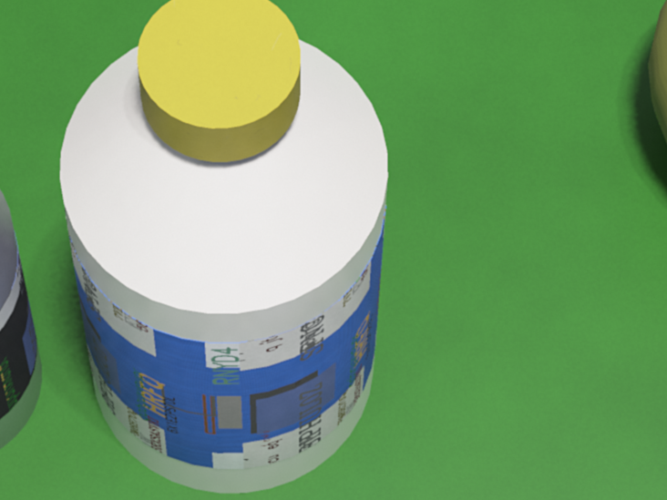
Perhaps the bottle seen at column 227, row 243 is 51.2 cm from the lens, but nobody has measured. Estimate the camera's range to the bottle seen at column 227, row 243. roughly 50.5 cm
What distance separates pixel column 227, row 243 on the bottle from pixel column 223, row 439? roughly 7.7 cm
